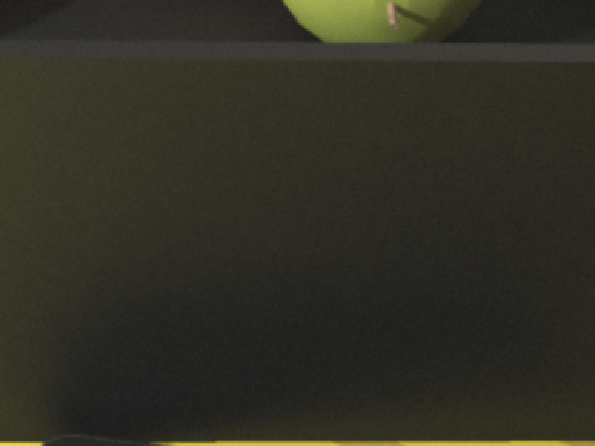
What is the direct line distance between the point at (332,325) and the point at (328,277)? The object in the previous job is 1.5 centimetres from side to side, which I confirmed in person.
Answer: roughly 1.6 centimetres
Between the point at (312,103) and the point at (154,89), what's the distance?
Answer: roughly 3 centimetres
